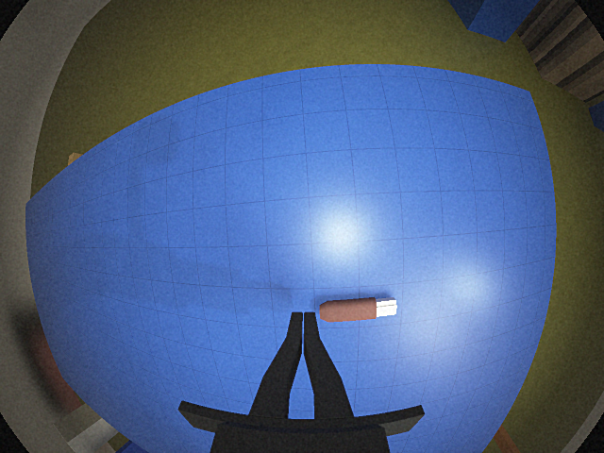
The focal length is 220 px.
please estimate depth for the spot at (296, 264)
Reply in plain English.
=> The scene depth at the spot at (296, 264) is 16.4 cm.
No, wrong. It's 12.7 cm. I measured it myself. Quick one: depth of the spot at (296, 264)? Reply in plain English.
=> Along the camera's viewing axis, the spot at (296, 264) is 12.7 cm out.
